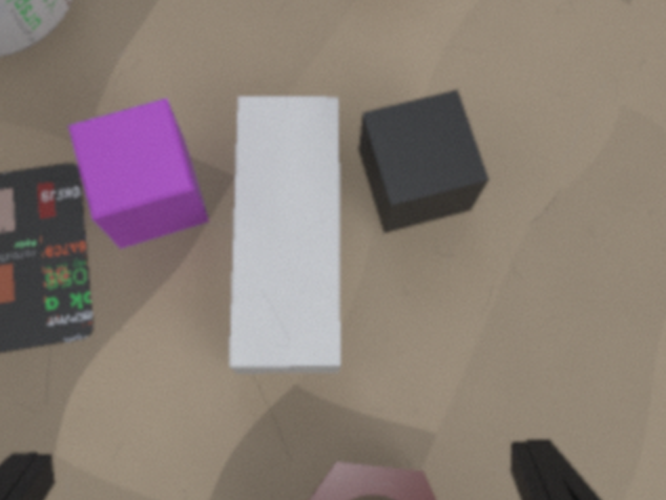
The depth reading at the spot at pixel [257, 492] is 0.22 metres.
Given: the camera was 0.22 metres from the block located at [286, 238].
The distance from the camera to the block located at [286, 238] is 0.22 metres.
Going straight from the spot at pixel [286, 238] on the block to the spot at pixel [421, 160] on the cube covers 0.043 metres.
